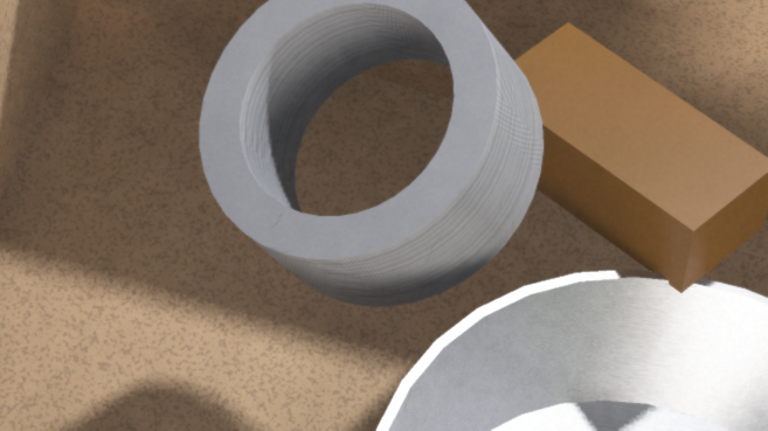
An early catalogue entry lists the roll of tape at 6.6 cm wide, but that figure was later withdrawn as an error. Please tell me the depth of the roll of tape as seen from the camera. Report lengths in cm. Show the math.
Real size ≈ 11.6 cm
Opposite edges: (252, 14), (494, 256)
Size in the image = √((494 − 252)² + (256 − 14)²) = 342 px
Focal length ≈ 2770 px
Depth = focal length × real size / size in the image = 2770 × 11.6 / 342 = 94.0 cm
